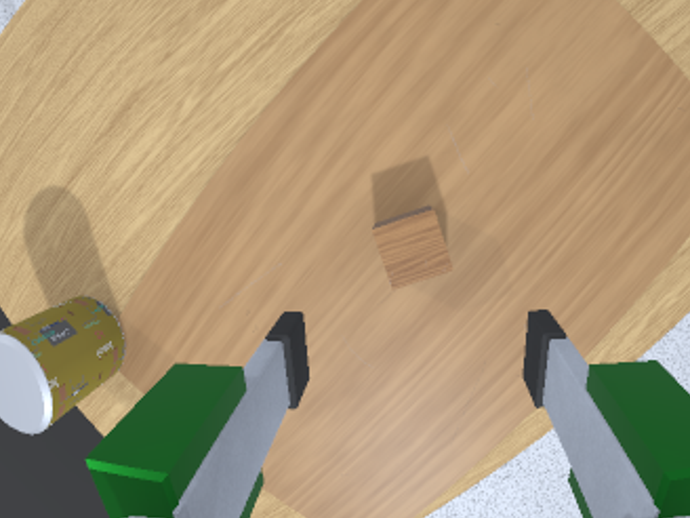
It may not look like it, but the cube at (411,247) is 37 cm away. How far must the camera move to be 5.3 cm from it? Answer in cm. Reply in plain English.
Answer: It works out to 31.7 cm.
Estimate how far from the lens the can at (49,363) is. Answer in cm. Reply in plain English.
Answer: That's 34.6 cm.
